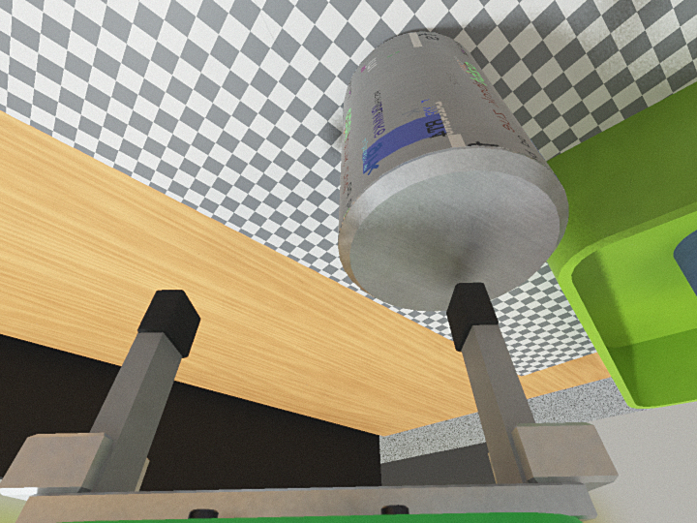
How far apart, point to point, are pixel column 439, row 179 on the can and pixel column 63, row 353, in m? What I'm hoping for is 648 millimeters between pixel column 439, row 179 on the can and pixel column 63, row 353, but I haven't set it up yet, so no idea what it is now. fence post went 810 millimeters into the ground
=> 0.542m
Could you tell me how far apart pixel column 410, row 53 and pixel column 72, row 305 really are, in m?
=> 0.389m
